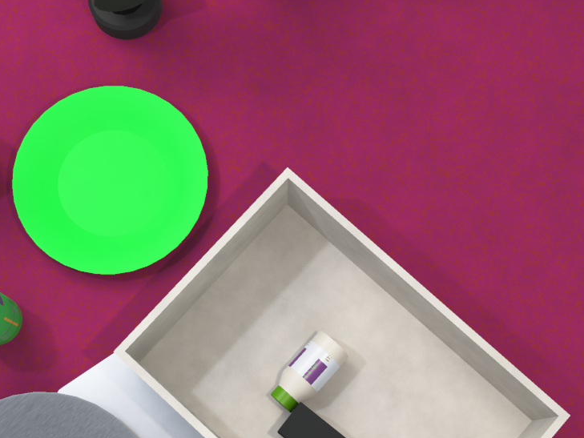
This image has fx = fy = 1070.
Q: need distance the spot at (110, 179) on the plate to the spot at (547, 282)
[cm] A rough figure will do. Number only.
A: 51
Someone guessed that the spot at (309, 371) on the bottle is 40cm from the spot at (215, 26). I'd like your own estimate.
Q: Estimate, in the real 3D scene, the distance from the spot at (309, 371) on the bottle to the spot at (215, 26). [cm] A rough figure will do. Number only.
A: 43
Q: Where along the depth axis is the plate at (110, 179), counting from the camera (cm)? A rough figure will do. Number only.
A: 124
